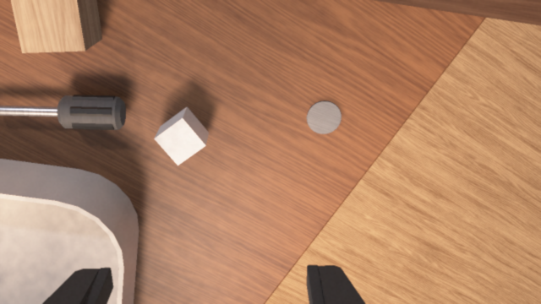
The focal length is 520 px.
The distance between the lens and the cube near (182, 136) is 367 millimeters.
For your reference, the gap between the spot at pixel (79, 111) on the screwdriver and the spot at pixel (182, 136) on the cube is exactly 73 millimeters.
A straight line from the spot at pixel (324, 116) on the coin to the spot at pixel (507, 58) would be 1028 millimeters long.
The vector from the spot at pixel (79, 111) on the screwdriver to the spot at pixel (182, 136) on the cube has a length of 73 millimeters.
